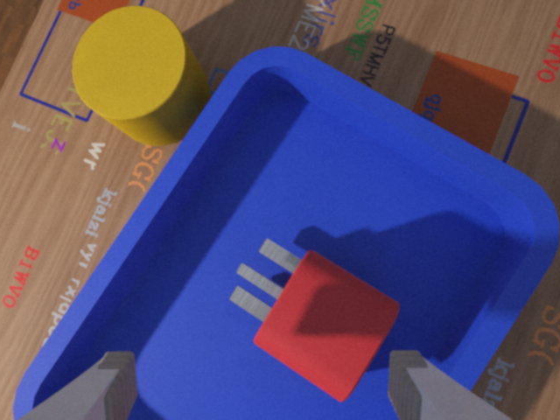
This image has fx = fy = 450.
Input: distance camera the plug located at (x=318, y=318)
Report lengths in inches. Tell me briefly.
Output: The depth is 5.7 in.
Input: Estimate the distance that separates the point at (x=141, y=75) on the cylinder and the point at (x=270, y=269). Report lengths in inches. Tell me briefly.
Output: About 3.7 in.
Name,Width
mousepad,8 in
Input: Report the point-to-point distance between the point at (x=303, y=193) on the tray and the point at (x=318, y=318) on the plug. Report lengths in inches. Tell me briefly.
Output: 2.5 in
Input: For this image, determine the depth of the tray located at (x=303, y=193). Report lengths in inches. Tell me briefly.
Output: 7.6 in from the camera.
